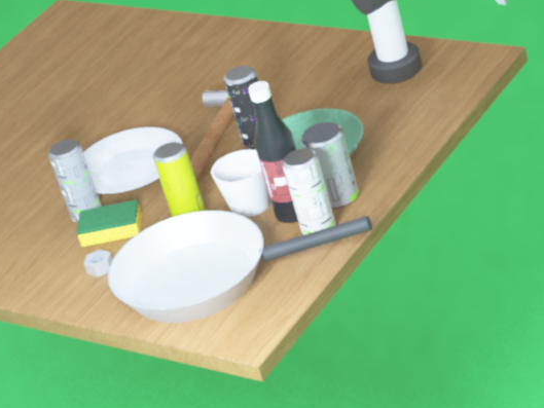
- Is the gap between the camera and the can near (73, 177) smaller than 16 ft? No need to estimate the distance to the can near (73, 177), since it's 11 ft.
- yes
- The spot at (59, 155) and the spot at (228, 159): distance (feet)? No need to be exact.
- Straight line: 1 ft.
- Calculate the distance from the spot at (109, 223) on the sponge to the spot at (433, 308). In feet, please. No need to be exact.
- I get 4 ft.
